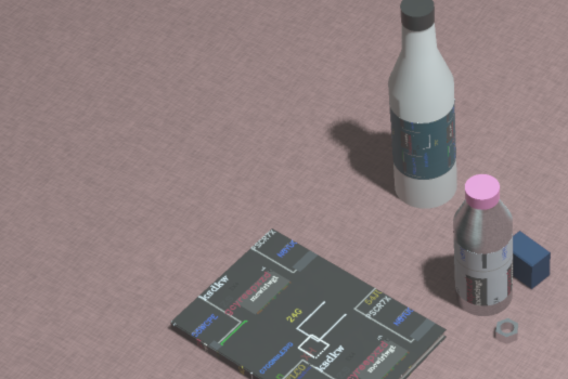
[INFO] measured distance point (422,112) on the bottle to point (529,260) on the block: 0.17 metres.
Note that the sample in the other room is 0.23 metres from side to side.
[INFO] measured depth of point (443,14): 2.09 metres.
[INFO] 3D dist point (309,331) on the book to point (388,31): 0.41 metres.
